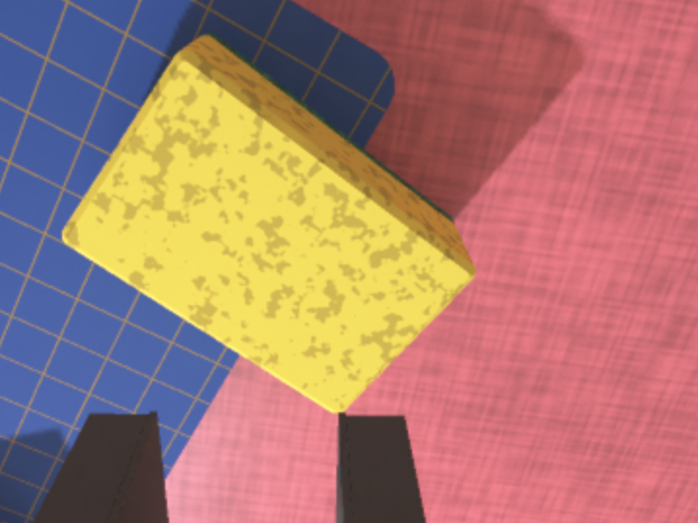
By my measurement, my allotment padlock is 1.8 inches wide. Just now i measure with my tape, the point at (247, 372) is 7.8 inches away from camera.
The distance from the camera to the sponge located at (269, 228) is 5.6 inches.
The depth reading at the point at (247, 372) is 7.8 inches.
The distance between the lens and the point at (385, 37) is 6.3 inches.
